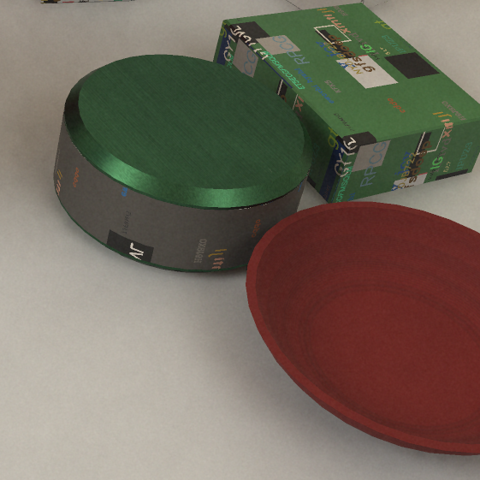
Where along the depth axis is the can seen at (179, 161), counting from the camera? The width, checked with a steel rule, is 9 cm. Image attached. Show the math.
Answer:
Real span ≈ 9.0 cm (your figure)
Edge pixels: (58, 142), (304, 185)
Span in pixels = √((304 - 58)² + (185 - 142)²) = 250 px
Focal length ≈ 1220 px
Distance = focal length × real span / span in pixels = 1220 × 9.0 / 250 = 43.9 cm
